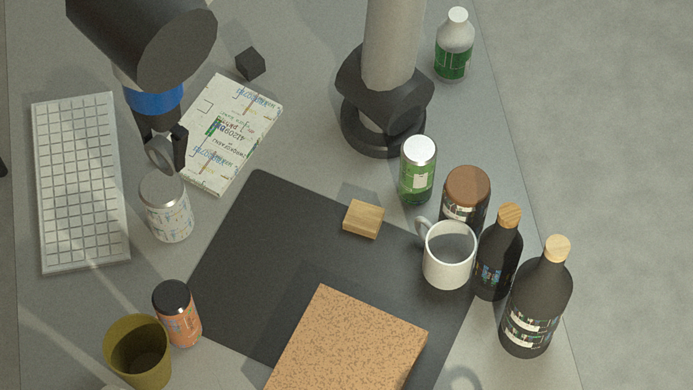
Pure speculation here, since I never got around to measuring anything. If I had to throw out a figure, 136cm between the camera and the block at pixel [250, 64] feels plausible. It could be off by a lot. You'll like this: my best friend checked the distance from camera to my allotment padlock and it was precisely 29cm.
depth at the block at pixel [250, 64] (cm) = 179
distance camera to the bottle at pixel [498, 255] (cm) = 150
